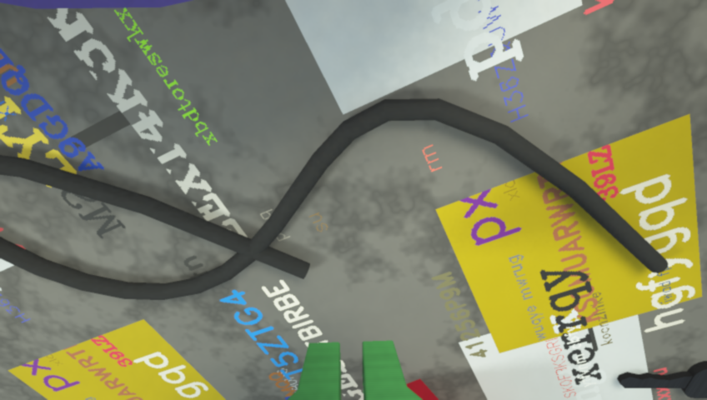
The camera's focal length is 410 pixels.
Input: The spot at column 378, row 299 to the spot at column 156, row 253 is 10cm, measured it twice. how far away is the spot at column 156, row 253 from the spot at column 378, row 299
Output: 10cm
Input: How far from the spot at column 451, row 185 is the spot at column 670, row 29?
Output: 8cm
